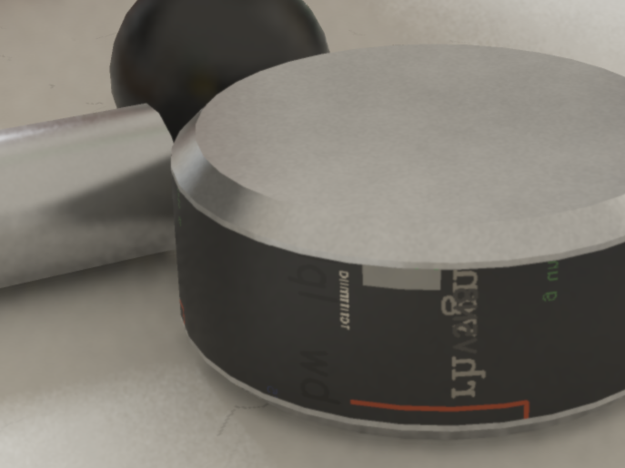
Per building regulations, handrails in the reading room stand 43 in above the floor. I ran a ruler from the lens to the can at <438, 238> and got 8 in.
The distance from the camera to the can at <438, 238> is 8 in.
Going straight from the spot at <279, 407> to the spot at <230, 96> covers 2 in.
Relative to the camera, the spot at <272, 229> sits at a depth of 8 in.
